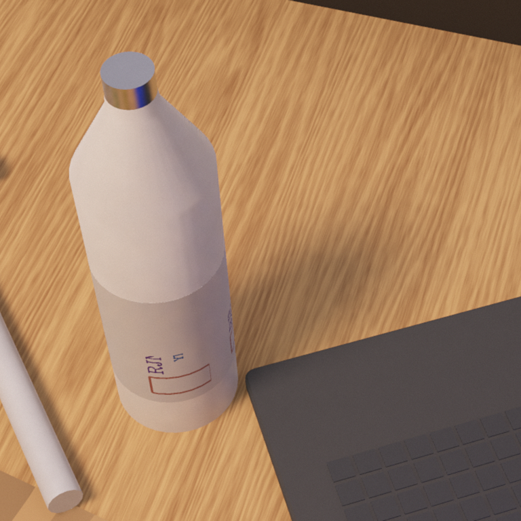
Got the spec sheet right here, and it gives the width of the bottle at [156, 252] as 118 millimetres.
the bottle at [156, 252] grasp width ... 118 millimetres
